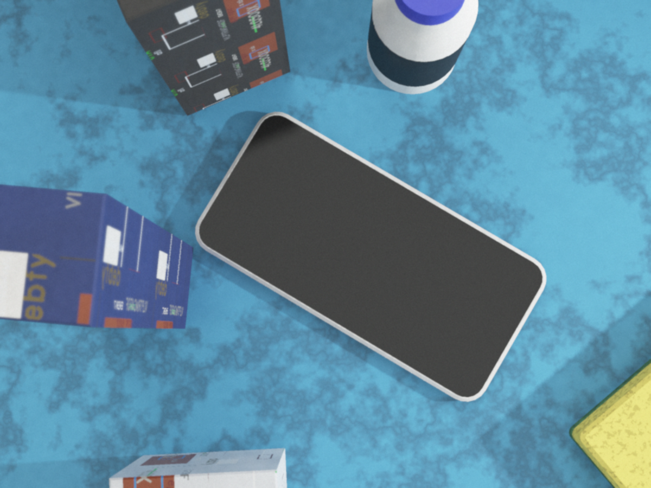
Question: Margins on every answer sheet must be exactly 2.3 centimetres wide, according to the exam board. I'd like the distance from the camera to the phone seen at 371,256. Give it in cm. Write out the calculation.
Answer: Real size ≈ 7.6 cm
Opposite edges: (330, 324), (412, 187)
Apparent size = √((412 - 330)² + (324 - 187)²) = 160 px
Focal length ≈ 1010 px
Depth = focal length · real size / apparent size = 1010 · 7.6 / 160 = 48.0 cm
